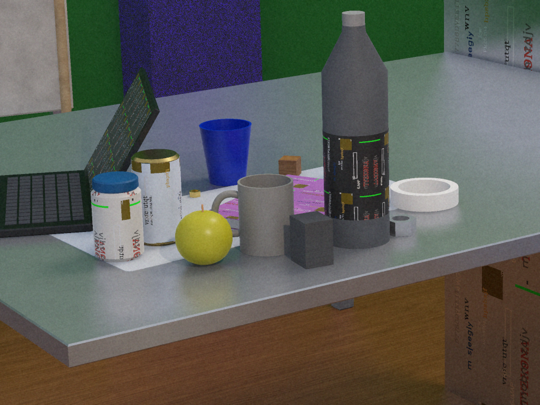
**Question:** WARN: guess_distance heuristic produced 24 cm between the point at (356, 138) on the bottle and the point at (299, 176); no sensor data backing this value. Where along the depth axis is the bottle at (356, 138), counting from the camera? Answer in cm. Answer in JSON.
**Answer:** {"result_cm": 214}

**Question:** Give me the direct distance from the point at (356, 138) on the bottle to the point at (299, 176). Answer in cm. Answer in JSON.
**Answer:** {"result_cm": 36}

